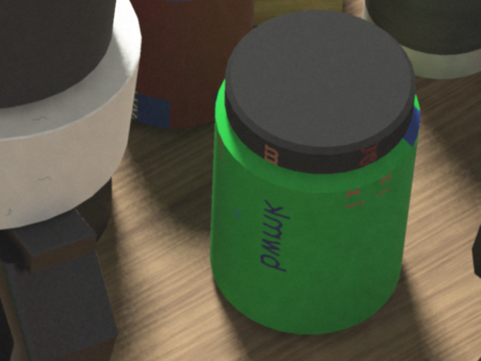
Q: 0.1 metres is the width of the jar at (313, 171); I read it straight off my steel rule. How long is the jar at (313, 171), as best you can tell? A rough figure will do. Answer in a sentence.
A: It's 0.17 metres long.
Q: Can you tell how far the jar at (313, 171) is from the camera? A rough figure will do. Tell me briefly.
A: 1.36 metres from the camera.
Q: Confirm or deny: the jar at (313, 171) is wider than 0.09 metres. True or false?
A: true
